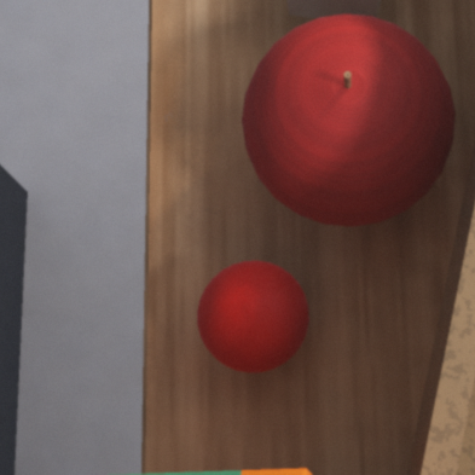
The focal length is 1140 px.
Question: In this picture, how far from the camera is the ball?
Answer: 0.417 meters.

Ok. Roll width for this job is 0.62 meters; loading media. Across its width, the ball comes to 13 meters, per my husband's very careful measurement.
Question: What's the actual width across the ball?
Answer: 13 meters can't be right. It looks like about 0.041 meters.

